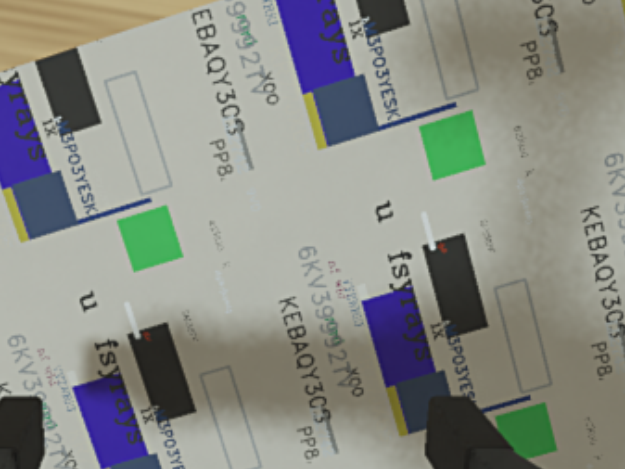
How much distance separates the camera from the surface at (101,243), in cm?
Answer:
Around 19 centimetres.
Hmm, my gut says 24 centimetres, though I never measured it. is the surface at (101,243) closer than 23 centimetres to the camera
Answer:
Yep.
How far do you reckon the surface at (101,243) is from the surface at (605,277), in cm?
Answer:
Somewhere around 13 centimetres.
